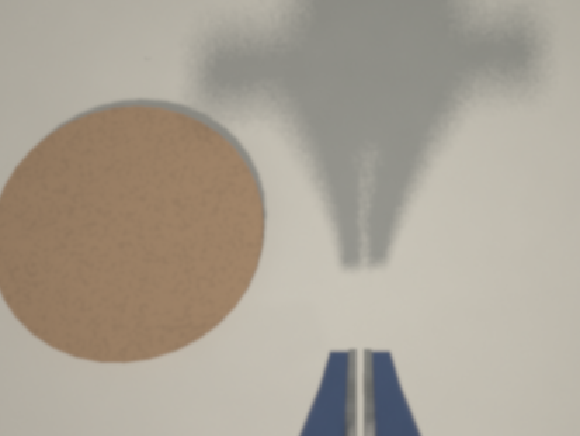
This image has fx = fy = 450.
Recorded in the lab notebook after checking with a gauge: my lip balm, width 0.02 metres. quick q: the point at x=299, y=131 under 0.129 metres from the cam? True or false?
False
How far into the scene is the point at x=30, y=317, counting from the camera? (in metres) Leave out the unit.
0.168
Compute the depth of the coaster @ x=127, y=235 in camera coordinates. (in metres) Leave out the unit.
0.172
